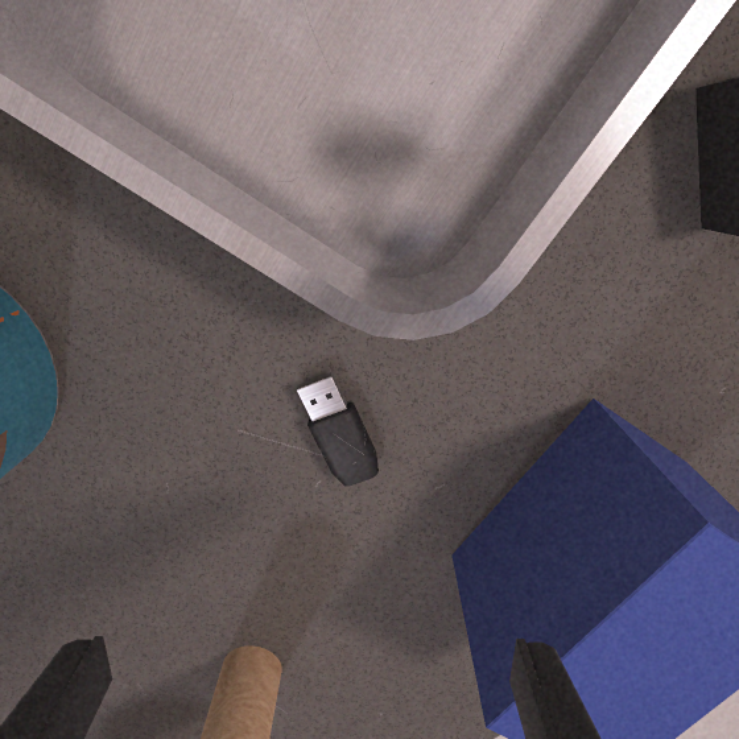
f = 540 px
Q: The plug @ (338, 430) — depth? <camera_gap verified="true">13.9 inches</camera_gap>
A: 13.9 inches
